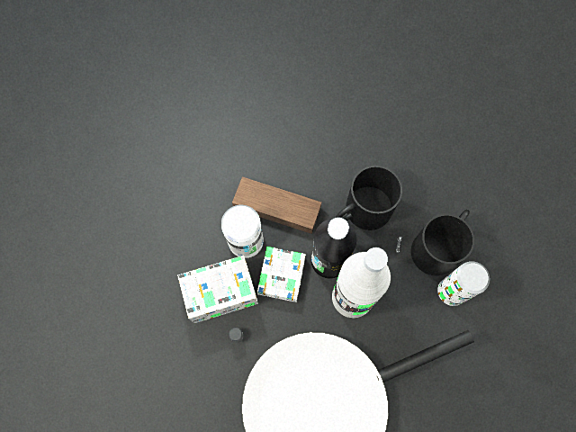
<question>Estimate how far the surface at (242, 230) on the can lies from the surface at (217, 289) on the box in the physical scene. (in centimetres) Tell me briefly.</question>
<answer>It's about 11.4 cm.</answer>
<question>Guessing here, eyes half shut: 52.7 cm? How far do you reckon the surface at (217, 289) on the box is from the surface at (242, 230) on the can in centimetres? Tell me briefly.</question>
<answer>That's roughly 11.4 cm.</answer>
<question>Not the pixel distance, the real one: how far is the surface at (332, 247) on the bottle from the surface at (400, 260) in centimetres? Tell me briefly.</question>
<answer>Roughly 22.4 cm in a straight line.</answer>
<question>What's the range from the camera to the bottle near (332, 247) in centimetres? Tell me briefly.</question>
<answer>Roughly 88.6 cm from the viewpoint.</answer>
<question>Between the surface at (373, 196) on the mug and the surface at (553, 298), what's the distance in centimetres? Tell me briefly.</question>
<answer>~37.5 cm</answer>
